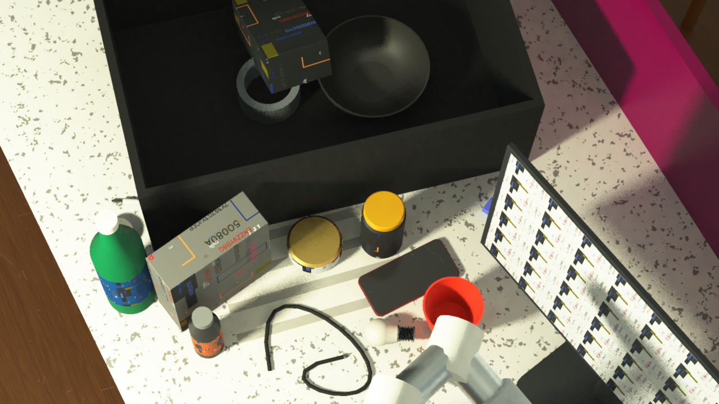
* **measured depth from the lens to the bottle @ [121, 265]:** 2.2 metres
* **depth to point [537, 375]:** 2.3 metres
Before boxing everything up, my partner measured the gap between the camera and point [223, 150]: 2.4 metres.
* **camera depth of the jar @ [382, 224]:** 2.2 metres
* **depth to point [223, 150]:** 2.4 metres
